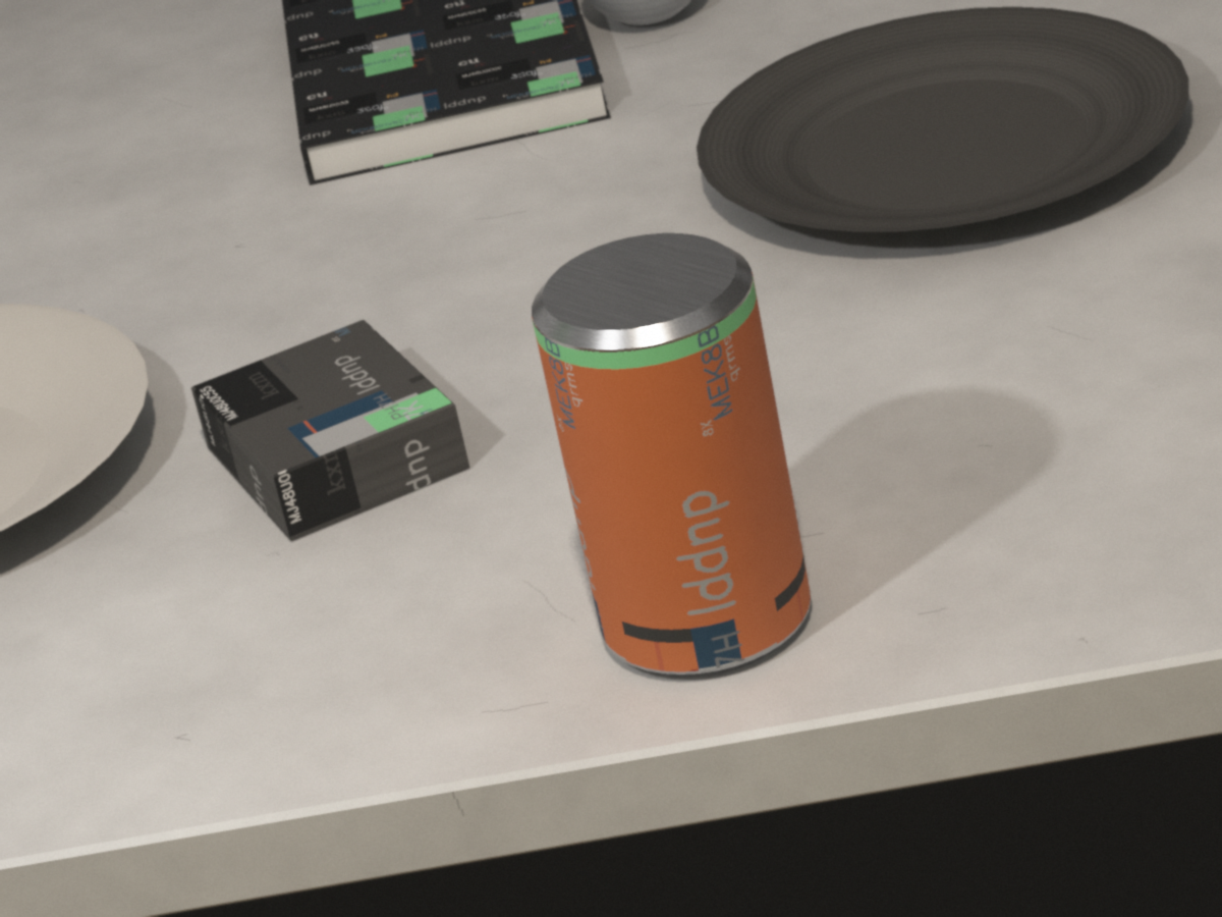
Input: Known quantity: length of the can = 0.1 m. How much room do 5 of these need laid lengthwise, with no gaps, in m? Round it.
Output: 0.5 m.
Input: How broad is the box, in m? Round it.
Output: 0.06 m.
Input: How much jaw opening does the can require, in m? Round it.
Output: 0.05 m.
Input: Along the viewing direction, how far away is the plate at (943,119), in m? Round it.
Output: 0.99 m.
